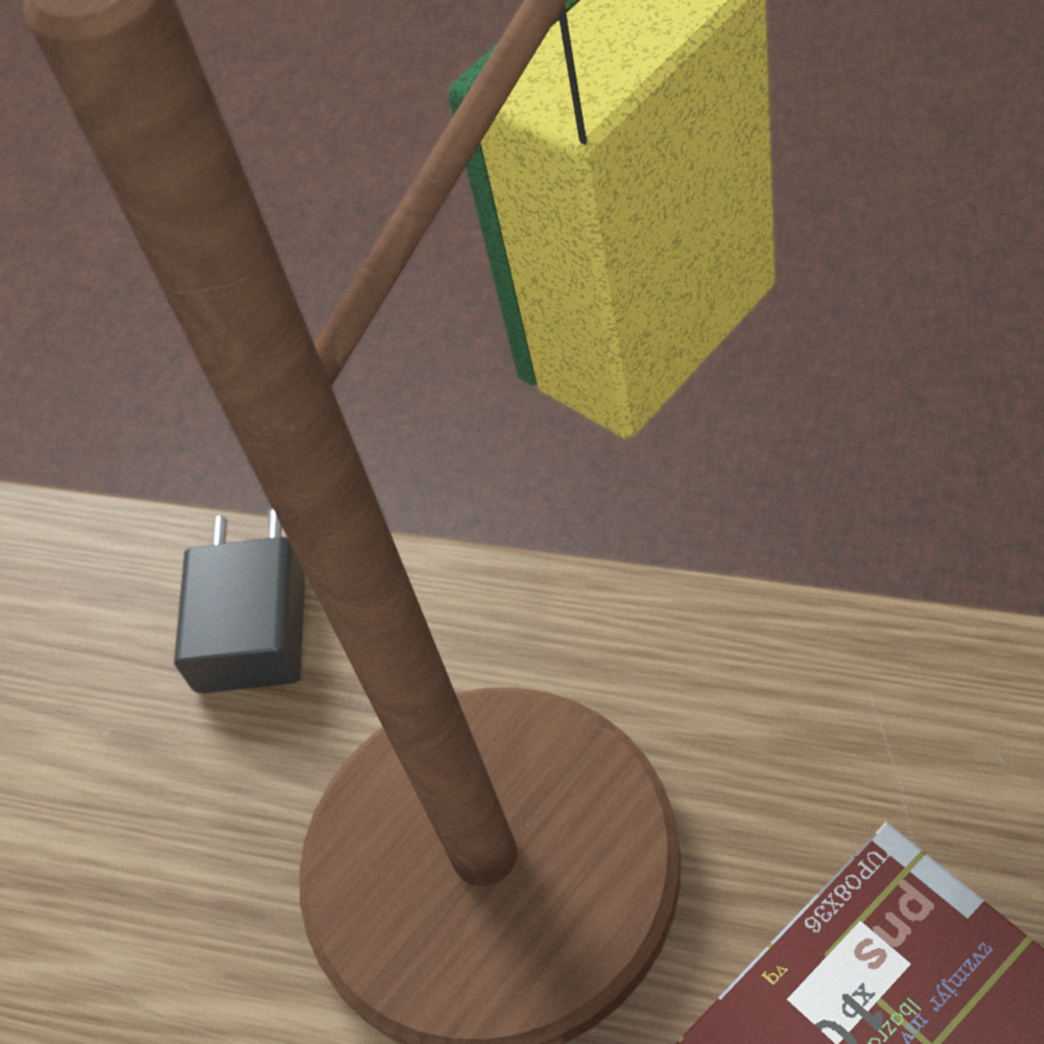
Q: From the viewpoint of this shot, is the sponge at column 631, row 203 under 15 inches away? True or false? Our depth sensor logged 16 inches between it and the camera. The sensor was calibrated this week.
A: False
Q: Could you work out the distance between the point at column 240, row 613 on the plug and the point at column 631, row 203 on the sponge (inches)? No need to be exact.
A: About 10 inches
